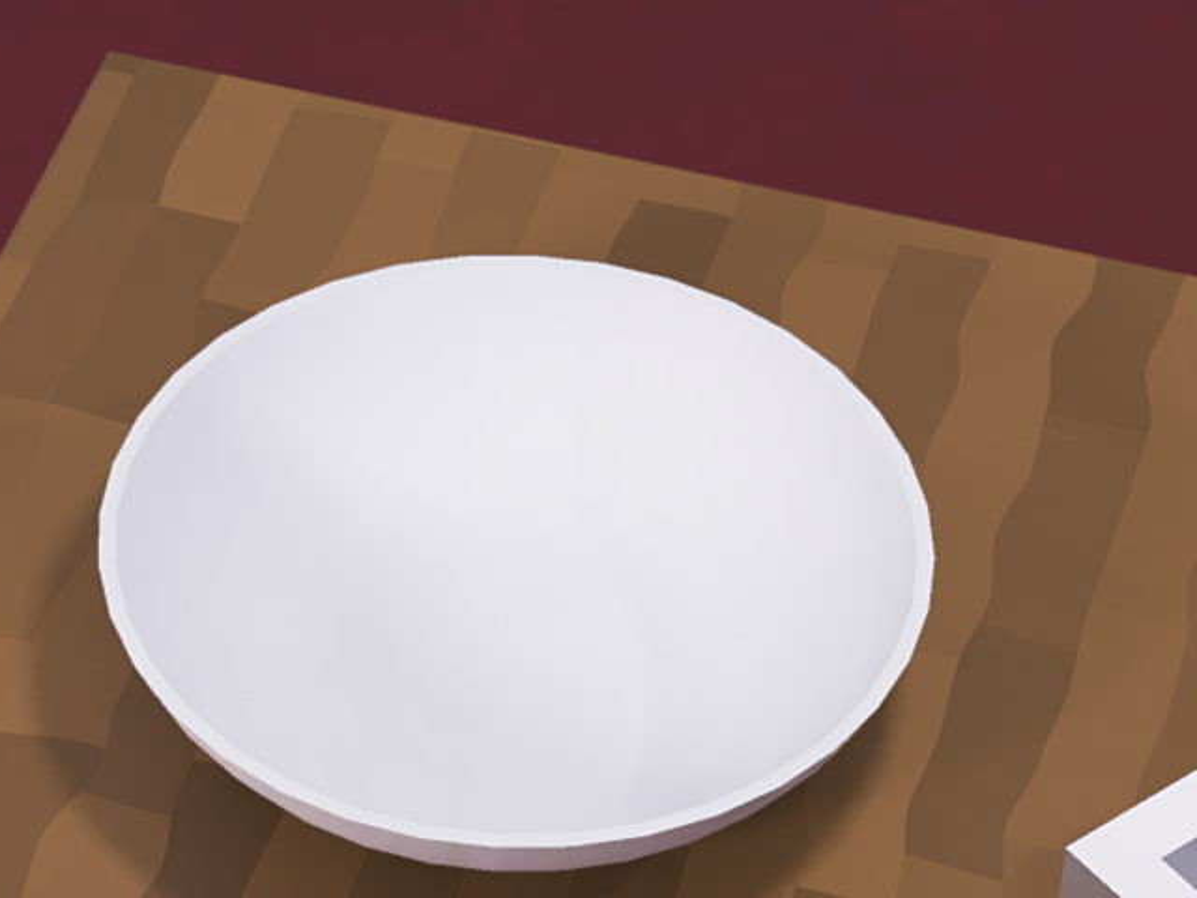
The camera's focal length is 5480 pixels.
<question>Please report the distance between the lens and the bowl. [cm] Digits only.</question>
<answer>105.8</answer>
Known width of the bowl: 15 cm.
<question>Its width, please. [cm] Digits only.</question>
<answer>15</answer>
